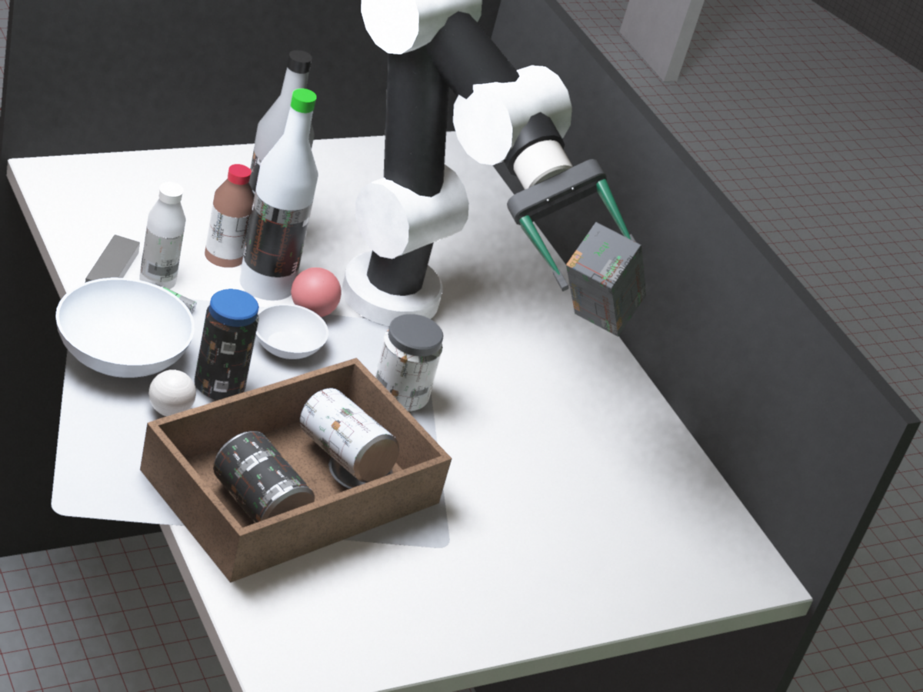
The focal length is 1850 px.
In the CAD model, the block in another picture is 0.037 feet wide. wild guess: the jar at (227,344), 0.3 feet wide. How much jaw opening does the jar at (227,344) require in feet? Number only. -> 0.2
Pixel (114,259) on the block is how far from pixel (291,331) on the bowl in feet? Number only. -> 0.8
